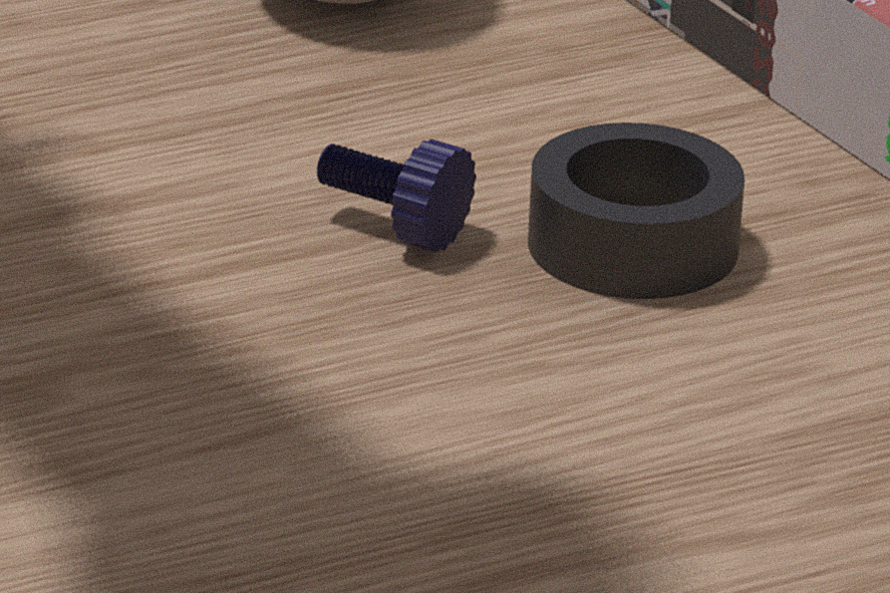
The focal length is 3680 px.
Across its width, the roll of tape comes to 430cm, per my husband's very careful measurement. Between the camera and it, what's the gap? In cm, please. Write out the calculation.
430cm can't be right, so I'll go by the picture.
Actual size ≈ 4.6 cm
Endpoints: (530, 205), (740, 216)
Apparent size = √((740 - 530)² + (216 - 205)²) = 210 px
Distance = focal length · actual size / apparent size = 3680 · 4.6 / 210 = 80.6 cm
